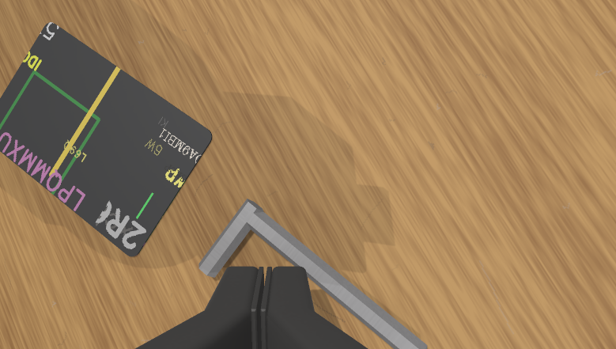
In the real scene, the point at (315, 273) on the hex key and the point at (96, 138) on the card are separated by 3.8 inches, point to point.
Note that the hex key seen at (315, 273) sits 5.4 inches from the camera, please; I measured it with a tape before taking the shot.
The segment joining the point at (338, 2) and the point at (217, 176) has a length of 2.9 inches.
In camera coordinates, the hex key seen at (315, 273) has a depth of 5.4 inches.
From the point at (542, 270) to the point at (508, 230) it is 0.6 inches.
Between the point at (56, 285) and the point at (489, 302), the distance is 6 inches.
